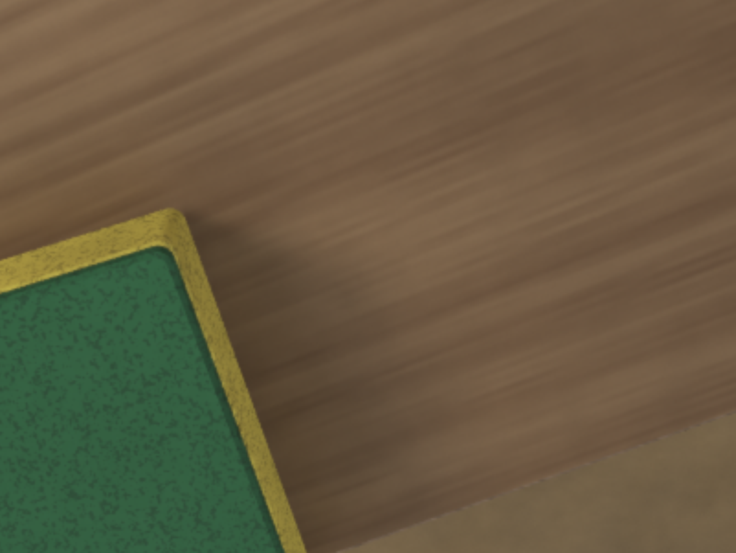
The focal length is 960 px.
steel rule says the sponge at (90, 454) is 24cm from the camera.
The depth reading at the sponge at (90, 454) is 24cm.
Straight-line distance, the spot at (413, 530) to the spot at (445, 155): 47.4cm.
